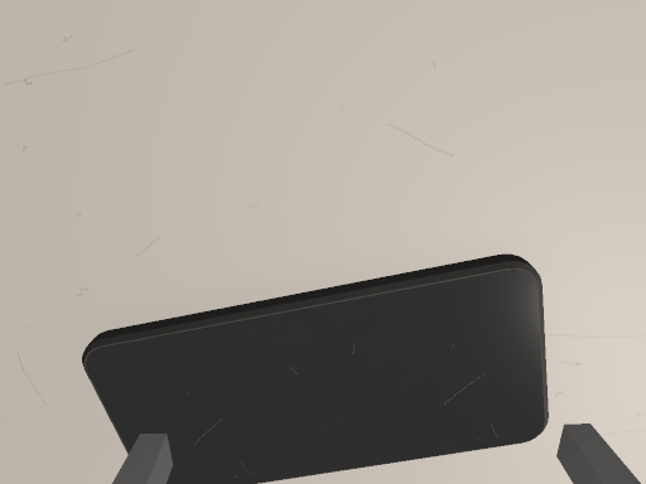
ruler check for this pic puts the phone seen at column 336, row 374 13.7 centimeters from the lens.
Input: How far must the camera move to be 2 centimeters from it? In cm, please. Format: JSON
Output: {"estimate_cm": 11.7}
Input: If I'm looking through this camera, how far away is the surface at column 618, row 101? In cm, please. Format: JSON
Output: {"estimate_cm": 11.4}
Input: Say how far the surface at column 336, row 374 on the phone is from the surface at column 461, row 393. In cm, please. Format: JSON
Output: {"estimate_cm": 4}
